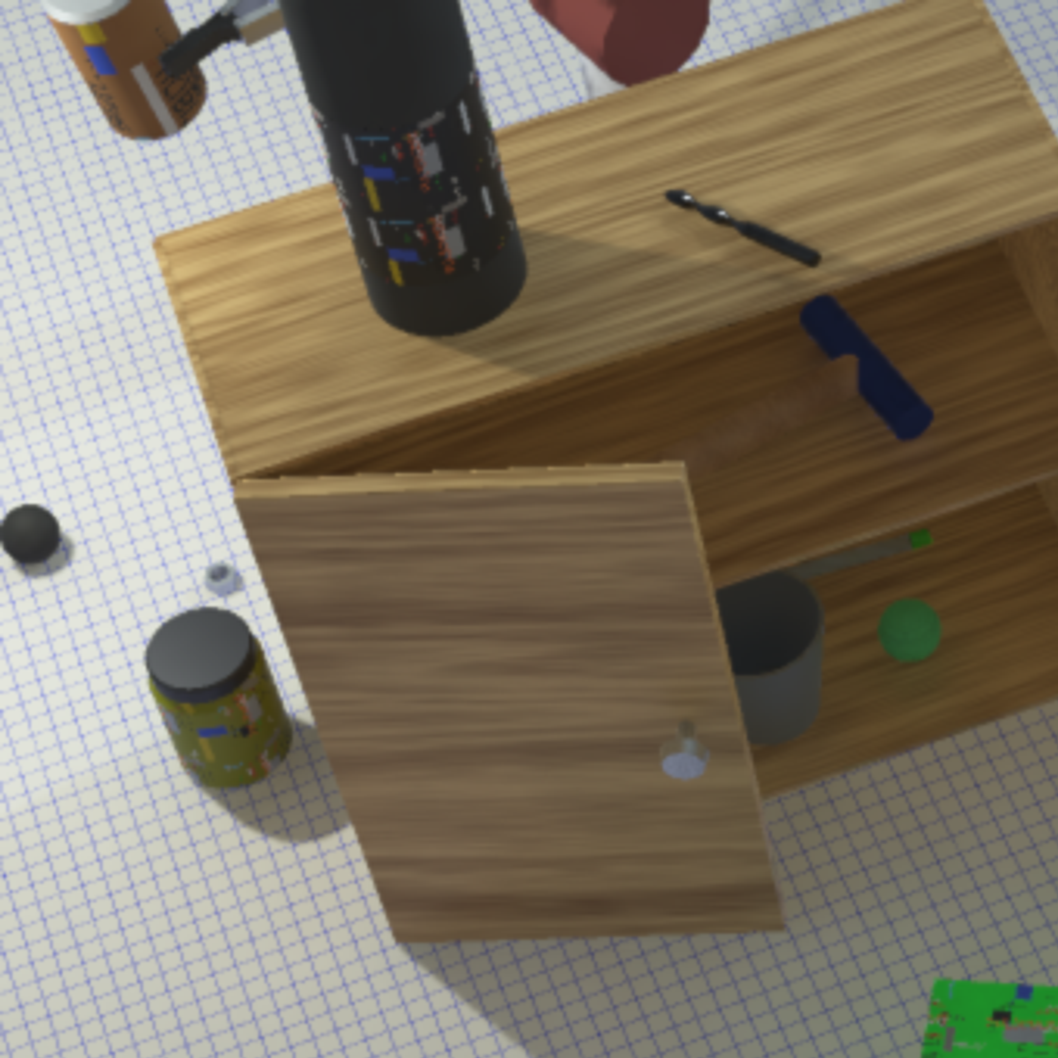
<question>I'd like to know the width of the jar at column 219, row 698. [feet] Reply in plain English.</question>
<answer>0.2 feet wide.</answer>
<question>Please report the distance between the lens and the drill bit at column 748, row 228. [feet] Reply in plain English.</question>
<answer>7.2 feet, roughly.</answer>
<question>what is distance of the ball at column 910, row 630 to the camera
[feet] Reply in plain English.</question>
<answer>Estimated at 8.3 feet.</answer>
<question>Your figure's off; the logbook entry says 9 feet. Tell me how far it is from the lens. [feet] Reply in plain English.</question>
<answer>You said it's 9 feet.</answer>
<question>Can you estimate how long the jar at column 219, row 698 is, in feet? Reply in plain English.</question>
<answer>0.4 feet.</answer>
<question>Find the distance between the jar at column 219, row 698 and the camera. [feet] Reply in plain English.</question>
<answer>It's 8.8 feet away.</answer>
